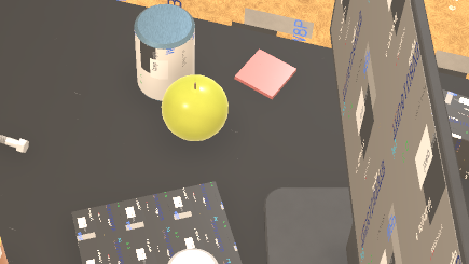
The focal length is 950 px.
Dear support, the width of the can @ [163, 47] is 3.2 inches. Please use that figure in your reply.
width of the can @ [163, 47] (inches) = 3.2
